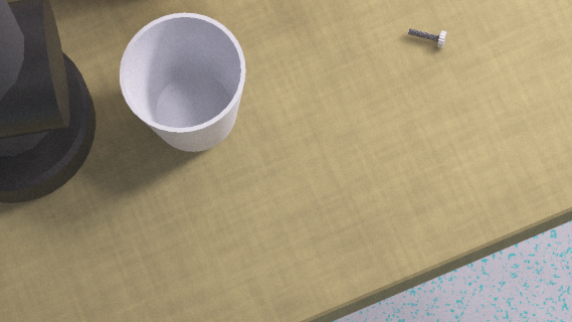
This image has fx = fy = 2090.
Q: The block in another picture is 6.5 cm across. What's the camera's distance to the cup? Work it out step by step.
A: Physical size ≈ 8.8 cm
Endpoints: (140, 30), (233, 123)
Size in pixels = √((233 − 140)² + (123 − 30)²) = 132 px
Depth = focal length × physical size ÷ size in pixels = 2090 × 8.8 ÷ 132 = 139.3 cm
